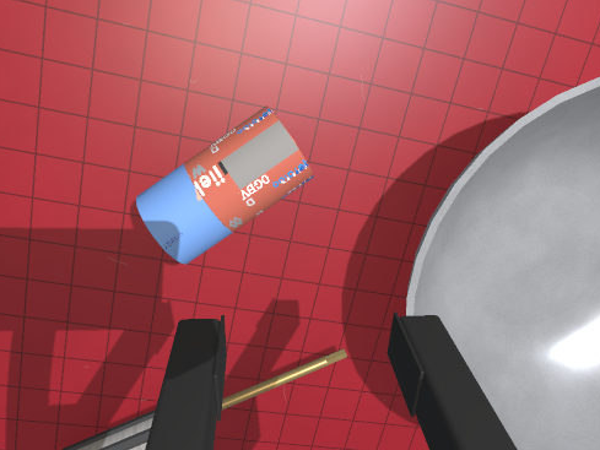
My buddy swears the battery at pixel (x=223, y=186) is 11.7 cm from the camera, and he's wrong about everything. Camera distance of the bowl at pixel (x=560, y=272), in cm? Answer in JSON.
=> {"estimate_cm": 21.7}
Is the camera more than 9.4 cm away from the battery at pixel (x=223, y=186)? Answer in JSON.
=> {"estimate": true}
